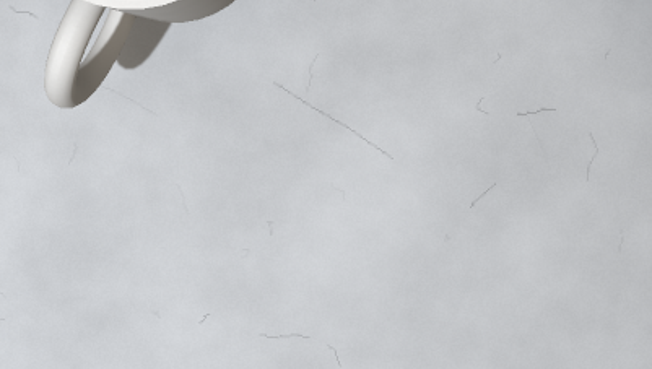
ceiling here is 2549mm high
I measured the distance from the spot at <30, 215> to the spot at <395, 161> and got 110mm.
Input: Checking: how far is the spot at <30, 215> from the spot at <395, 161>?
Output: 110mm.
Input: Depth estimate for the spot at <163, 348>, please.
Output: 281mm.
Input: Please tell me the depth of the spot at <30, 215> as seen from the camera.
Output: 274mm.
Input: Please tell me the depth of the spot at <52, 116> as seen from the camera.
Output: 270mm.
